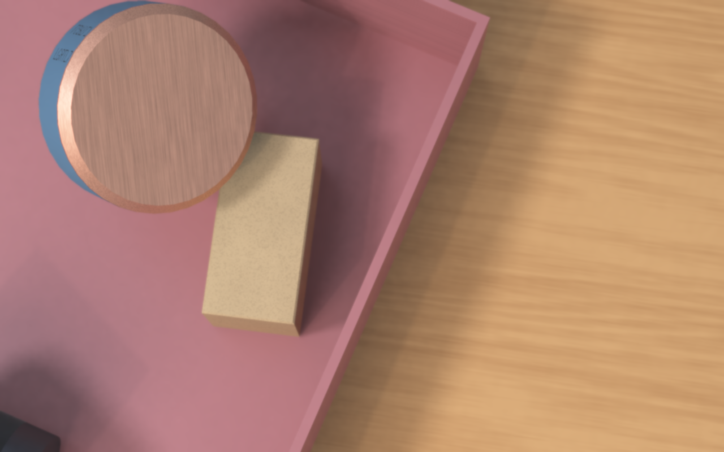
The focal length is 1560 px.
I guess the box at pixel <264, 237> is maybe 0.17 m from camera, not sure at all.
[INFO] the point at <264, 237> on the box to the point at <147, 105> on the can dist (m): 0.08
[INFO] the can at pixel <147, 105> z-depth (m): 0.62
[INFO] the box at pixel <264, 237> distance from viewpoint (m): 0.66
